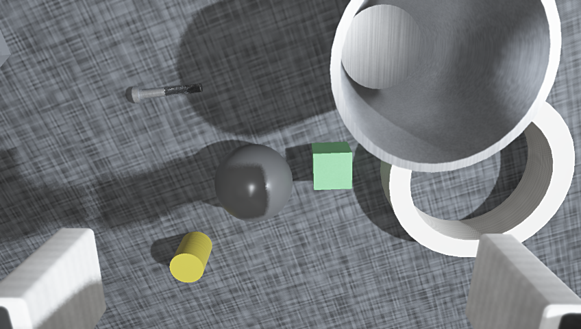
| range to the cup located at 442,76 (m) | 0.183 |
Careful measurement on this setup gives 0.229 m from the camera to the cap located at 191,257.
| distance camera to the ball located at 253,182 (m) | 0.197 |
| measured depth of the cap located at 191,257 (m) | 0.229 |
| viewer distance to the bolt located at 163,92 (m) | 0.216 |
